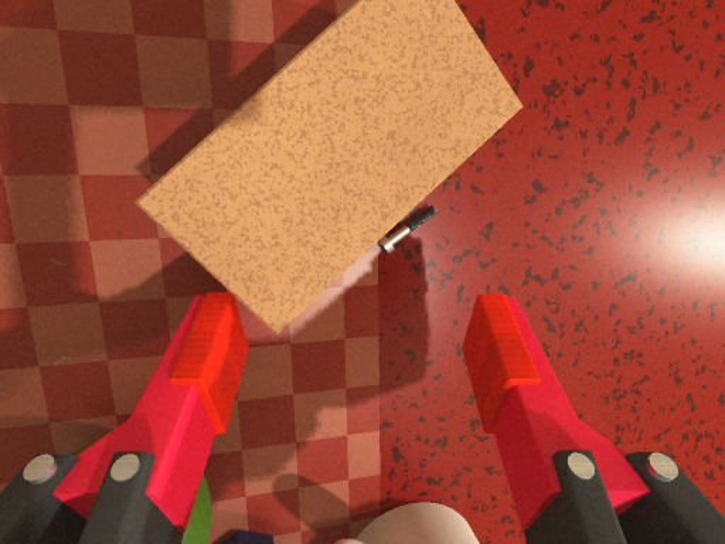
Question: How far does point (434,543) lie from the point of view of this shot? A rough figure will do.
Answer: Roughly 16 centimetres

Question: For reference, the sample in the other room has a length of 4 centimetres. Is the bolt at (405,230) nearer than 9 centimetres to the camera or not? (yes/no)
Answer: No

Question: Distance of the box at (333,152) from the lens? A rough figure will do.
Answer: Roughly 10 centimetres

